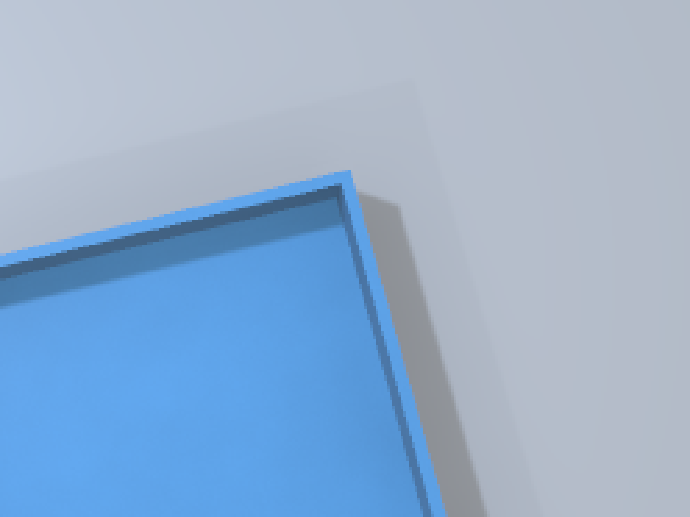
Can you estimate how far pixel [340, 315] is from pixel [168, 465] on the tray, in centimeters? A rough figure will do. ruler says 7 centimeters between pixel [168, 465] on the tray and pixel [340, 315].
7 centimeters
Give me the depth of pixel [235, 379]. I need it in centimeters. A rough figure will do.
34 centimeters
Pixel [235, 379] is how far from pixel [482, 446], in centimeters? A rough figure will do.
8 centimeters
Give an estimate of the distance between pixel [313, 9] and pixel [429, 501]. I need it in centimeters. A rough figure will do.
16 centimeters
